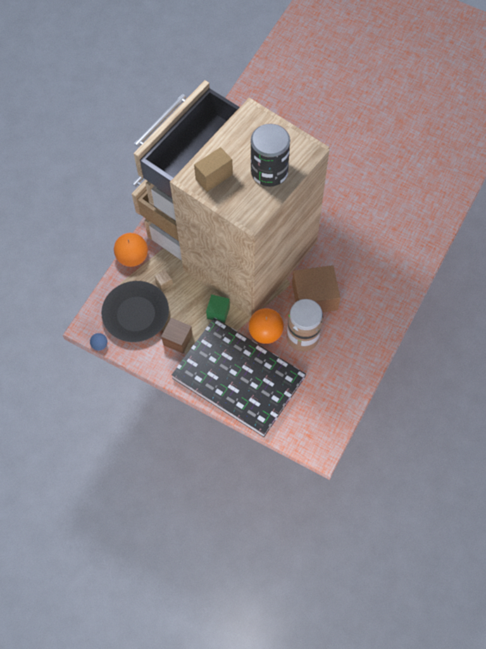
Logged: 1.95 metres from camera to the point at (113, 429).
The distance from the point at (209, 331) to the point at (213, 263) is 0.12 metres.
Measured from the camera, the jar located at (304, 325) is 1.4 metres away.
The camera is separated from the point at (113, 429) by 1.95 metres.
